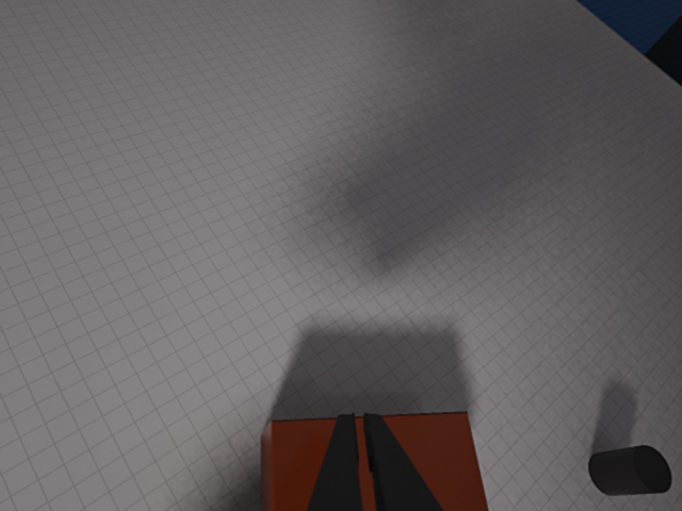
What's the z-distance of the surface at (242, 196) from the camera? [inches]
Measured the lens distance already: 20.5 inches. 20.5 inches
